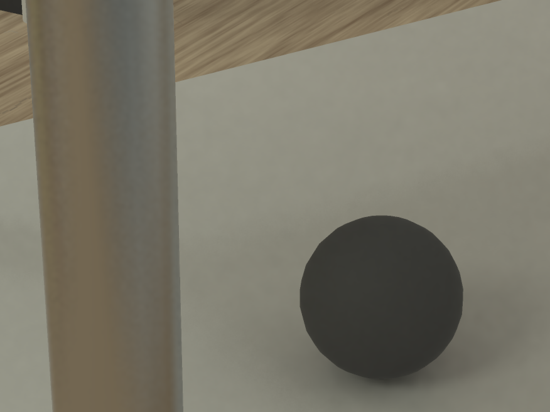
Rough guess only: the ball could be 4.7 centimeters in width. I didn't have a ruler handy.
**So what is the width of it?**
Around 3.9 centimeters

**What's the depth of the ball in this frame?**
Around 45.1 centimeters

